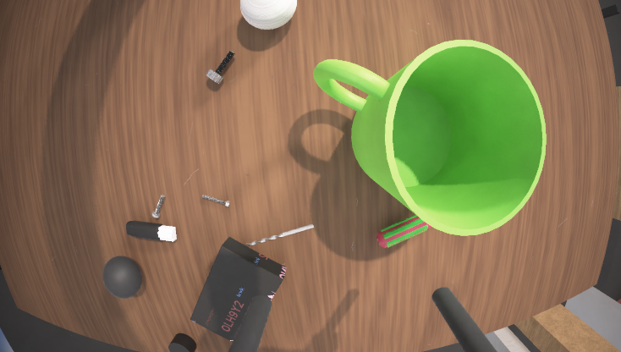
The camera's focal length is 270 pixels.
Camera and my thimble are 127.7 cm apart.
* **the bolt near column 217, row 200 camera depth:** 21.6 cm
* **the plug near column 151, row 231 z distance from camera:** 21.2 cm
